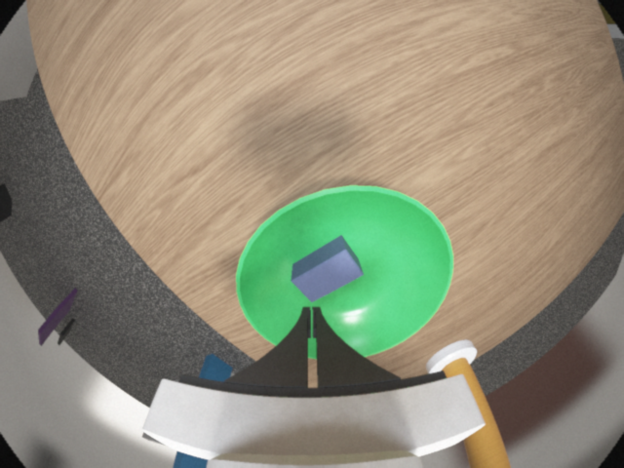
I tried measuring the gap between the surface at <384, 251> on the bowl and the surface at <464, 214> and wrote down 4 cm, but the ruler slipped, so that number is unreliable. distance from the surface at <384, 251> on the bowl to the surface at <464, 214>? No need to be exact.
9 cm

